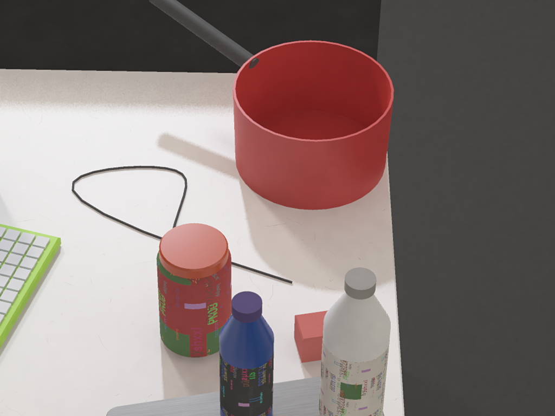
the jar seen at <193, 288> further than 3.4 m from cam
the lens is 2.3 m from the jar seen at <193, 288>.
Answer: nope
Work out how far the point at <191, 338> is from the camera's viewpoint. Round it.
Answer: 2.4 m
